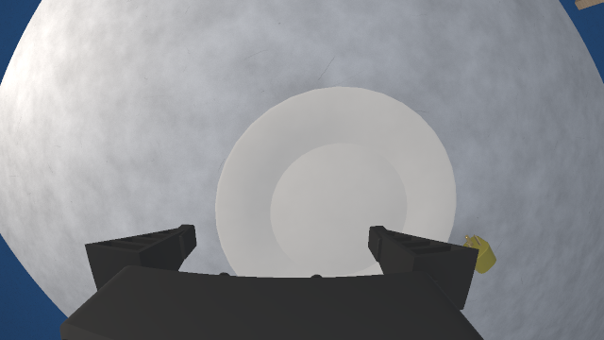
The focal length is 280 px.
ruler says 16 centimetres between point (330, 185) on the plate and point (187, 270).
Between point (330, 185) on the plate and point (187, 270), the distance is 16 centimetres.
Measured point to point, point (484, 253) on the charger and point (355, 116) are 18 centimetres apart.
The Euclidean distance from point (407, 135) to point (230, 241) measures 17 centimetres.
